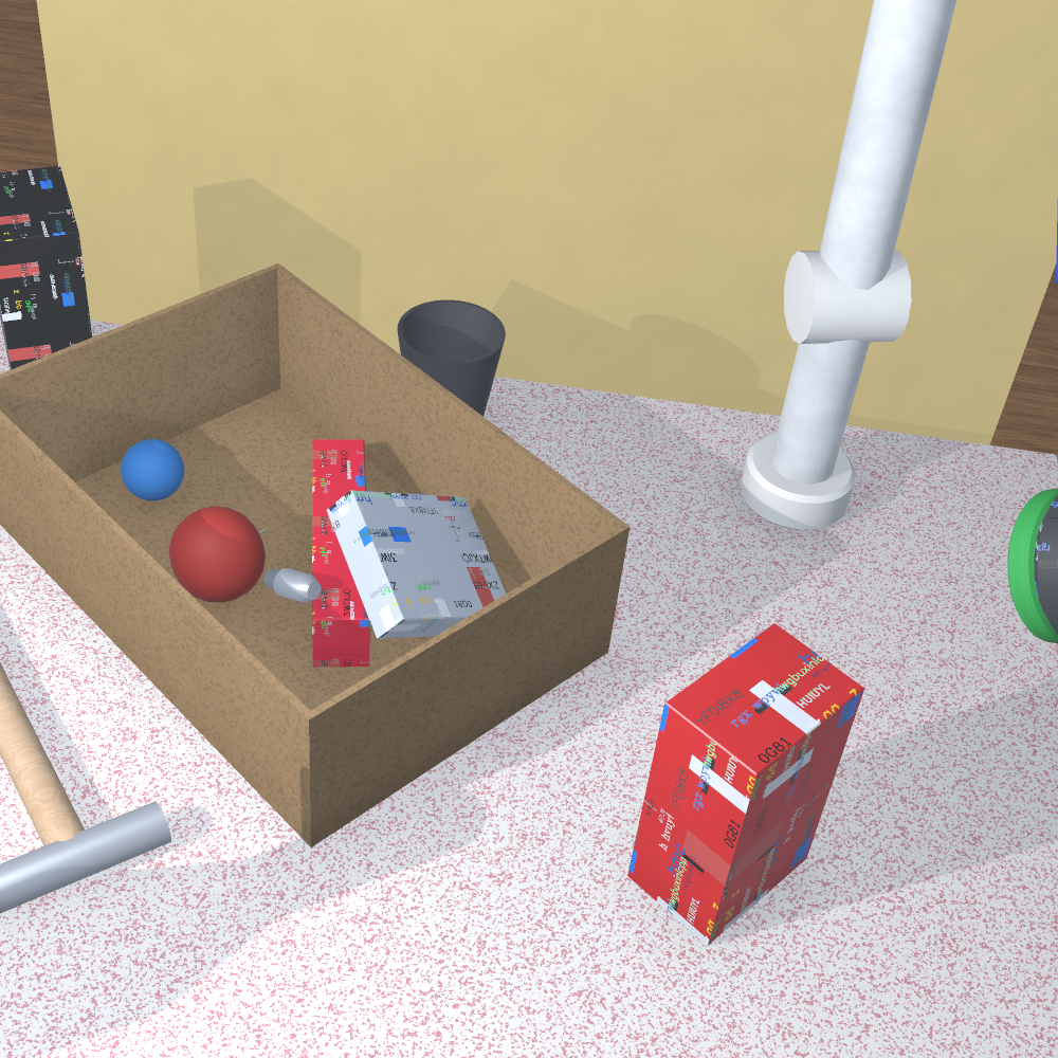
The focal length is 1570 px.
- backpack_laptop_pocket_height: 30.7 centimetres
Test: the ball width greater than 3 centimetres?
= Yes.
